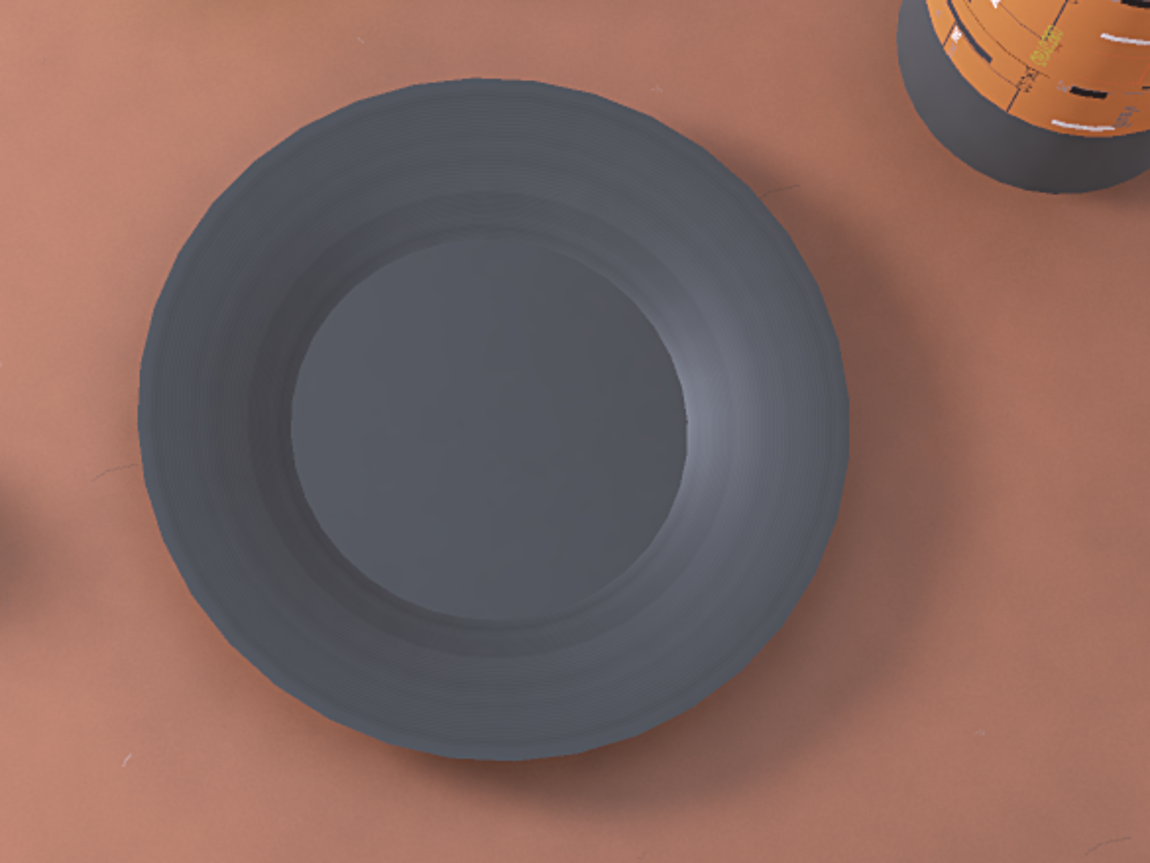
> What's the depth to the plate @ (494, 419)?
1032 mm from the camera.
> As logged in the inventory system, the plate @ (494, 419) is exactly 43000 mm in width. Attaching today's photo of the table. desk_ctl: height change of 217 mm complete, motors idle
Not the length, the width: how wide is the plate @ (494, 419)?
43000 mm can't be right. It looks like about 164 mm.
